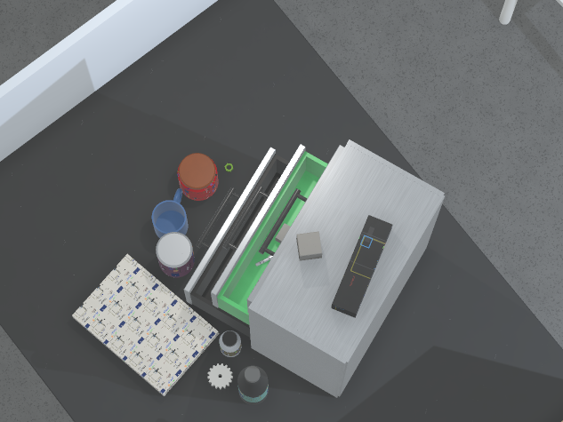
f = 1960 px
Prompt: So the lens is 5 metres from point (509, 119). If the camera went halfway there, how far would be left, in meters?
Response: 2.5 metres

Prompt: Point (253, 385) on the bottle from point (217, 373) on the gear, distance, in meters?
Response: 0.2 metres

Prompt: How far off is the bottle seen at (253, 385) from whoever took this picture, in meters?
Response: 3.91 metres

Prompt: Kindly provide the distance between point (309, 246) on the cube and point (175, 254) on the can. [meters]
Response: 0.49 metres

